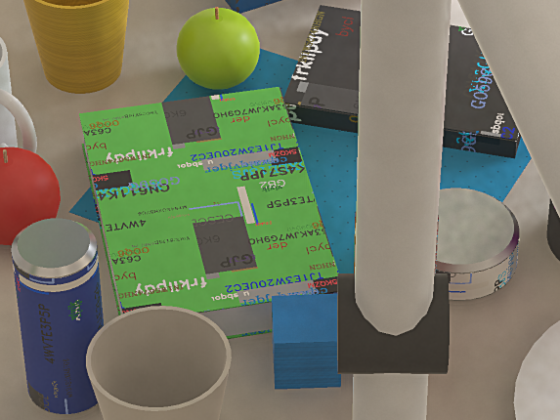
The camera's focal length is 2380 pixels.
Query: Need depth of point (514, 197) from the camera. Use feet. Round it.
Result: 6
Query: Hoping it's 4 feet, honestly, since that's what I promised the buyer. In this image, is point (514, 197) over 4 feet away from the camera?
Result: Yes
